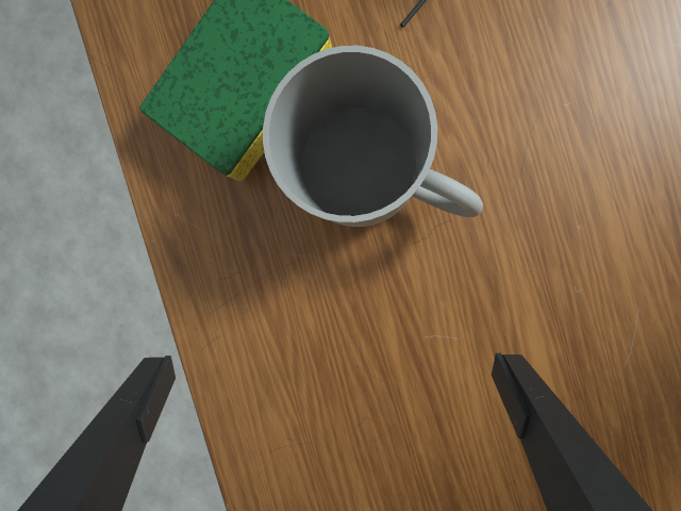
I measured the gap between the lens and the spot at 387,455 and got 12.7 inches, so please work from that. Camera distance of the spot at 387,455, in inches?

Depth: 12.7 inches.

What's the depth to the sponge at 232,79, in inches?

That's 11.2 inches.

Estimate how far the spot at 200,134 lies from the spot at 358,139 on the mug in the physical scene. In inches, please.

I get 4 inches.

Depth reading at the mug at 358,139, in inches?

The camera is 12.3 inches from the mug at 358,139.

